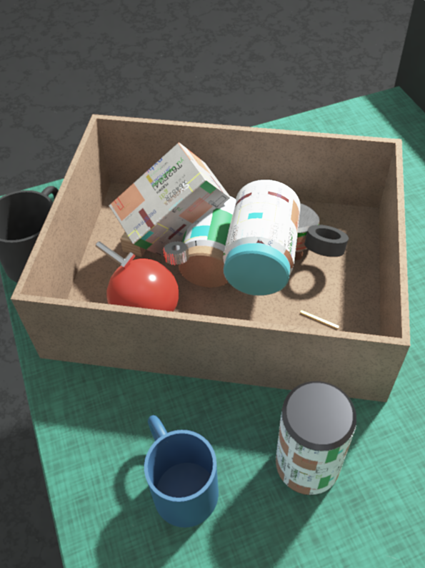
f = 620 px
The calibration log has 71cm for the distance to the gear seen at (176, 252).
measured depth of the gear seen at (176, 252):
71cm.
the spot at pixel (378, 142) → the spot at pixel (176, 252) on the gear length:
29cm.
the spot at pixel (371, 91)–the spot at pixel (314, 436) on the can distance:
182cm.
